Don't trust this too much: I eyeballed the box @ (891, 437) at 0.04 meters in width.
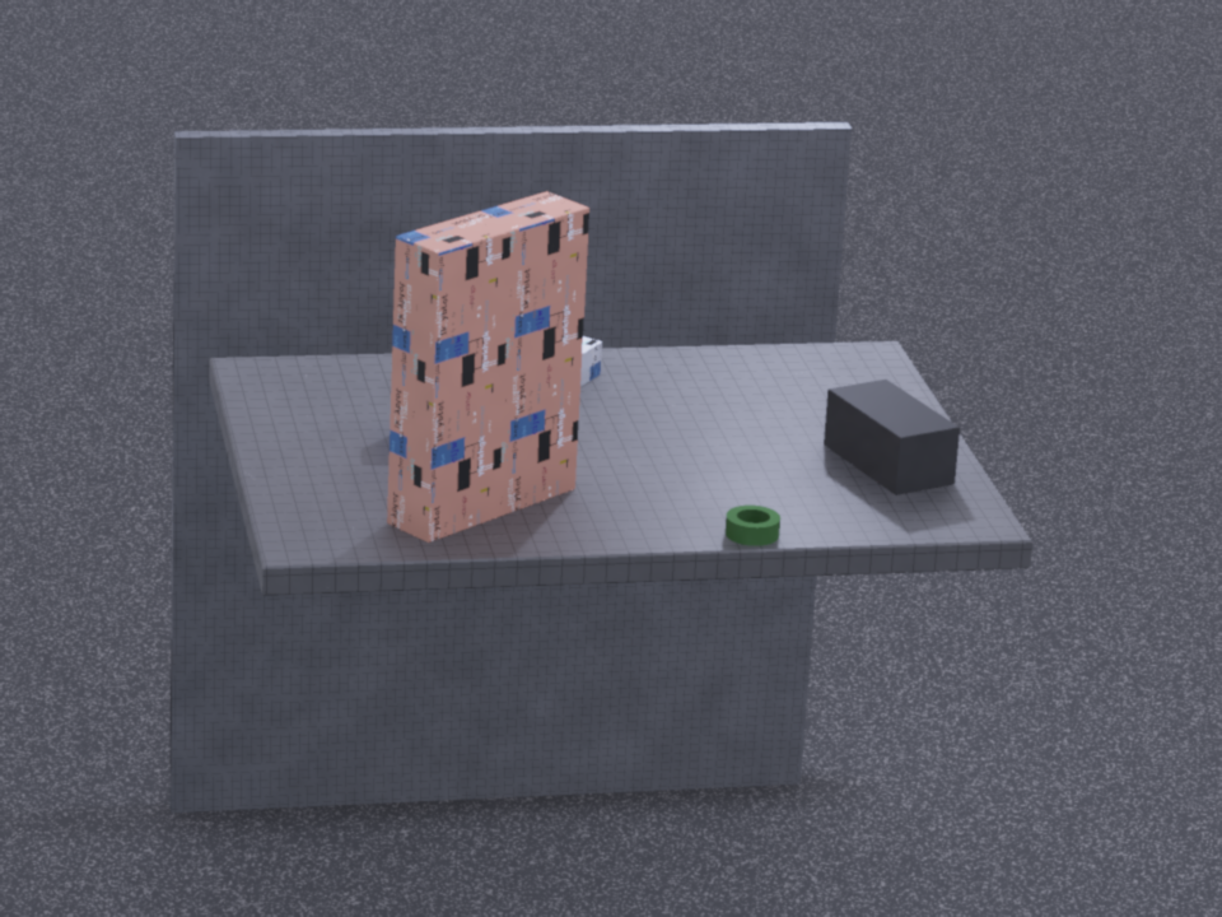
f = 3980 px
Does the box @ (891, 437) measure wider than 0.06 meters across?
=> Yes
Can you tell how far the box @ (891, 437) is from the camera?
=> 3.87 meters
